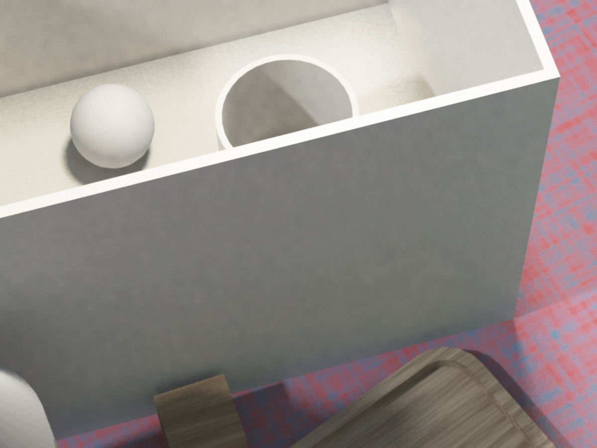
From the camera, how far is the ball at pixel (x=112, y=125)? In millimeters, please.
913mm.
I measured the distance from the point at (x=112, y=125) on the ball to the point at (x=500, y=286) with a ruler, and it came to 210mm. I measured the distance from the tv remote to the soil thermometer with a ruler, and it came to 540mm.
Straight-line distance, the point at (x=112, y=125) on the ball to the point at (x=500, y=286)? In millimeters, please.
210mm.
